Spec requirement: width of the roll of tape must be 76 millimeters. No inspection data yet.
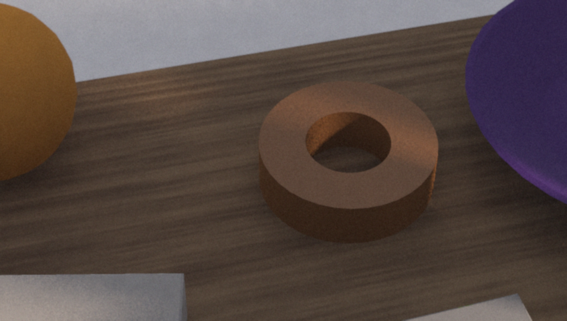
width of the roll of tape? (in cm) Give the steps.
Depth ~ 44.5 cm
Edges: (259, 162), (436, 162)
Size in pixels = 436 - 259 = 177 px
Focal length ~ 1220 px
Real size = depth * size in pixels / focal length = 44.5 * 177 / 1220 = 6.5 cm
